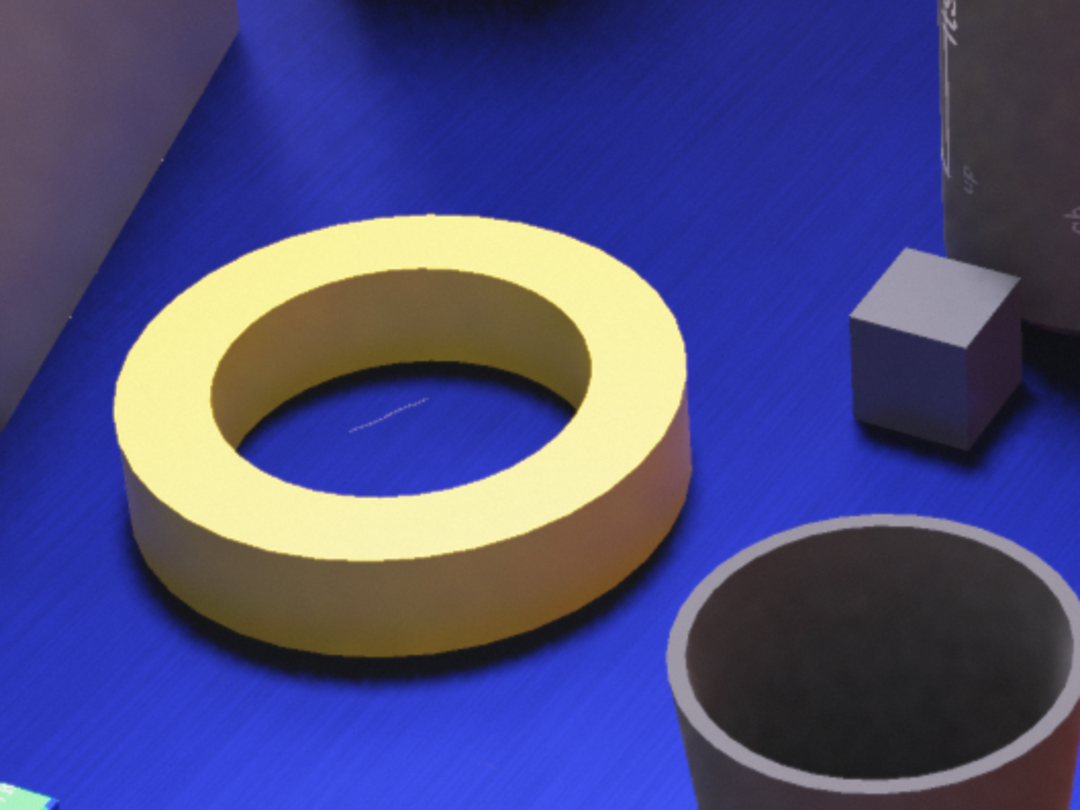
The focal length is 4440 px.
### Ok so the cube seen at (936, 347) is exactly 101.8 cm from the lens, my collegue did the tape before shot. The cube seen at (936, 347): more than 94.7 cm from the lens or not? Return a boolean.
True

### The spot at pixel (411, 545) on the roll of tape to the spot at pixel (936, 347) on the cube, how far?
13.3 cm.

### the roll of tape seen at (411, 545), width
12.7 cm.

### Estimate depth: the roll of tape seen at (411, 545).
96.2 cm.

